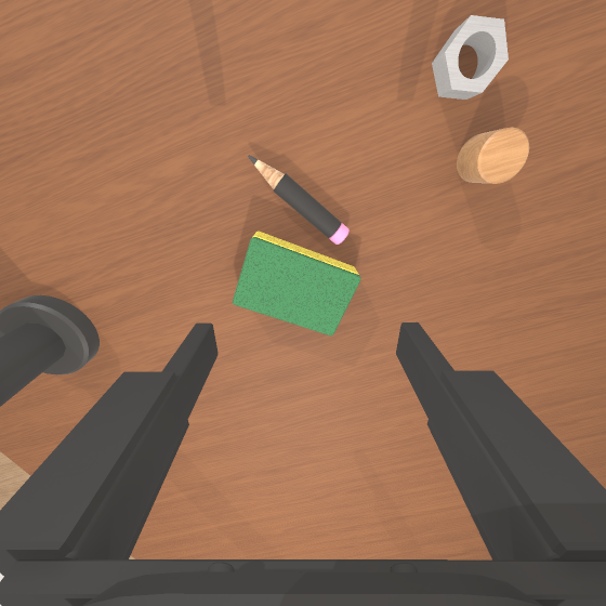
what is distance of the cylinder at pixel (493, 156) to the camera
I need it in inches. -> The distance between the lens and the cylinder at pixel (493, 156) is 7.7 in.
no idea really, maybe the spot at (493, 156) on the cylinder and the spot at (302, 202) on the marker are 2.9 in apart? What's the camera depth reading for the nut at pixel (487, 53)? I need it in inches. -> The nut at pixel (487, 53) has a depth from the camera of 7.4 in.
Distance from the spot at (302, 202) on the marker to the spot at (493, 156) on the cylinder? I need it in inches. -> Measured in 3D, the distance from the spot at (493, 156) on the cylinder to the spot at (302, 202) on the marker is 5.7 in.
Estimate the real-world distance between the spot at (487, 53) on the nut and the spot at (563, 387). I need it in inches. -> The vector from the spot at (487, 53) on the nut to the spot at (563, 387) has a length of 14.8 in.
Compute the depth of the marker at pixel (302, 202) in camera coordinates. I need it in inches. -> The distance between the lens and the marker at pixel (302, 202) is 8.8 in.
